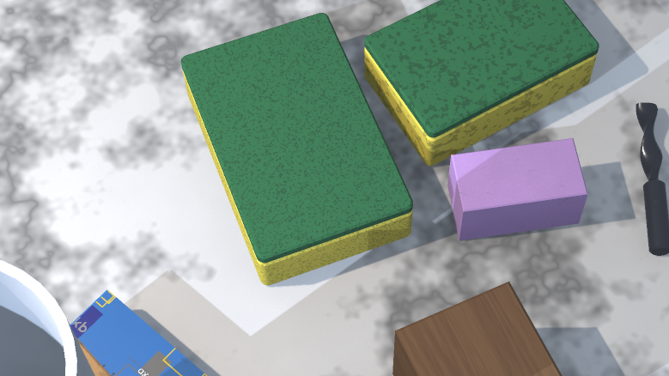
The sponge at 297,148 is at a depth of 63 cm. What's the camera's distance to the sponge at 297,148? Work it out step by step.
Distance = 63.0 cm (given)
Answer: 63.0 cm
